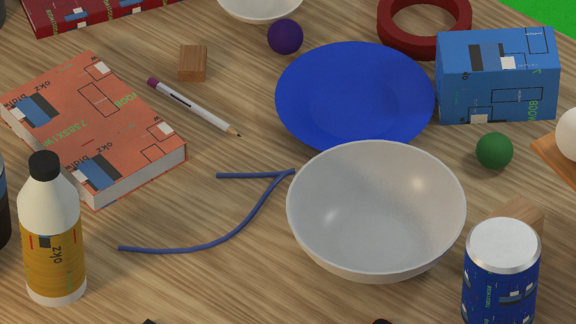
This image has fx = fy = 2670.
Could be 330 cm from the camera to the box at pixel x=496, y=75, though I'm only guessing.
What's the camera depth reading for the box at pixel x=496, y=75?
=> 281 cm
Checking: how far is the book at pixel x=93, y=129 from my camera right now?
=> 282 cm
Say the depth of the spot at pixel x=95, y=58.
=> 289 cm
